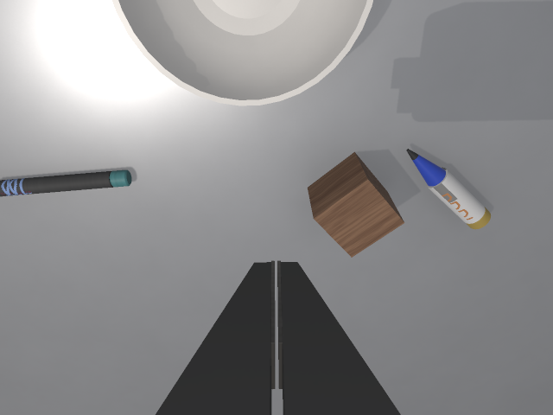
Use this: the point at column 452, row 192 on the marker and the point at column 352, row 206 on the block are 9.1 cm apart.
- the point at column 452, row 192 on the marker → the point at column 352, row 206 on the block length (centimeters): 9.1
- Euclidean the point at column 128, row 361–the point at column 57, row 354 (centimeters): 7.5
